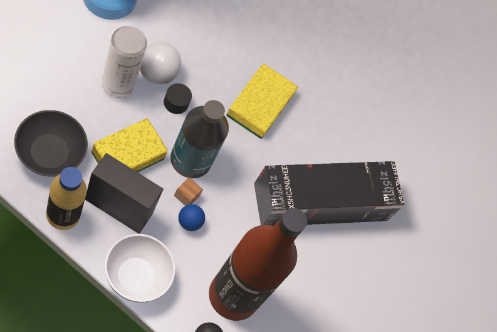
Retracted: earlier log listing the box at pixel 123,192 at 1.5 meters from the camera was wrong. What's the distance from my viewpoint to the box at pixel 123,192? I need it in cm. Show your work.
True span ≈ 10.1 cm
Edge pixels: (91, 173), (153, 212)
Span in pixels = √((153 − 91)² + (212 − 173)²) = 73 px
Focal length ≈ 980 px
Distance = focal length × true span ÷ span in pixels = 980 × 10.1 ÷ 73 = 135.6 cm
